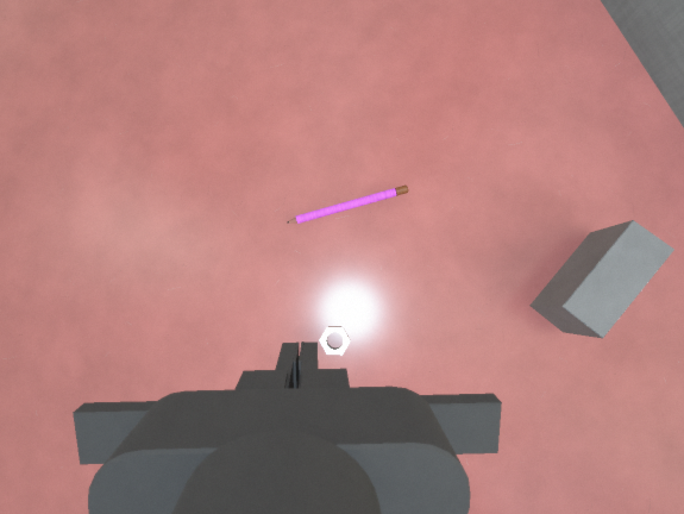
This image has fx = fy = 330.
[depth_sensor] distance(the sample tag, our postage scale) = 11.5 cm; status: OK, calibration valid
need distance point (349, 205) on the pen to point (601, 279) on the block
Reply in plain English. It's about 22.4 cm.
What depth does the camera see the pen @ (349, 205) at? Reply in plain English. It's about 33.6 cm away.
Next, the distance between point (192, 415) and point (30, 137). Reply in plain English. Roughly 47.4 cm.
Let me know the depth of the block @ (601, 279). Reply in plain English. About 27.5 cm from the camera.
